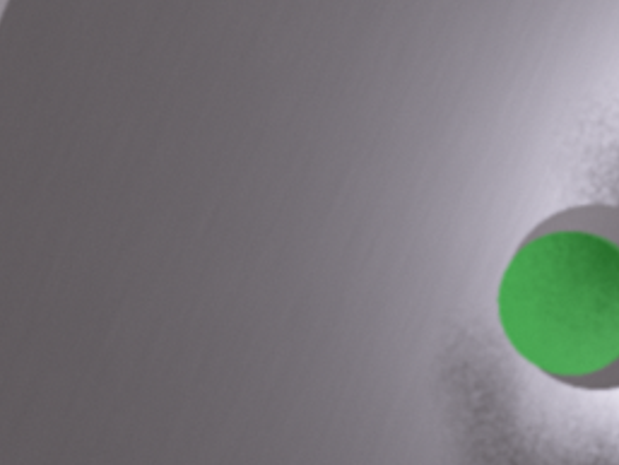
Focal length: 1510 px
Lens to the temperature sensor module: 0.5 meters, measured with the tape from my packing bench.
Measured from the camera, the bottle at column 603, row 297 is 0.312 meters away.
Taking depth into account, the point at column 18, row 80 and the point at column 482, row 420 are 0.194 meters apart.
